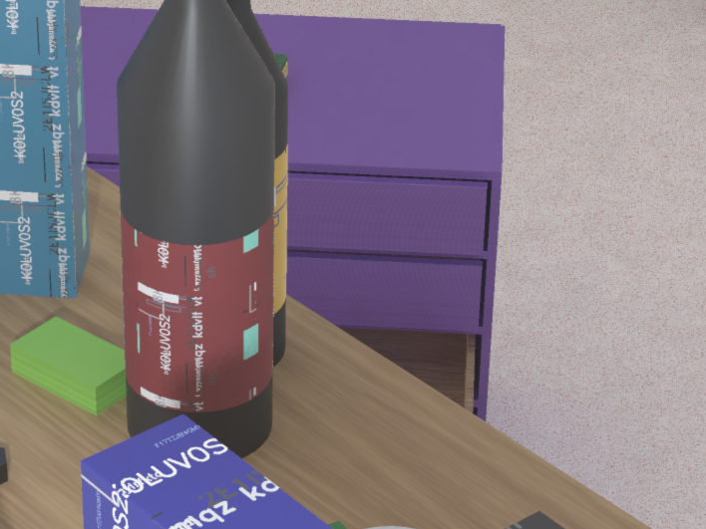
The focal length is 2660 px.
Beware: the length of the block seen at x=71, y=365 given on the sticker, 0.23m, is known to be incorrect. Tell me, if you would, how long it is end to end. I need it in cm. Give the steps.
Distance from the camera ≈ 163.6 cm
Endpoints: (22, 337), (125, 390)
Span in pixels = √((125 - 22)² + (390 - 337)²) = 116 px
Real span = distance from the camera × span in pixels / focal length = 163.6 × 116 / 2660 = 7.1 cm
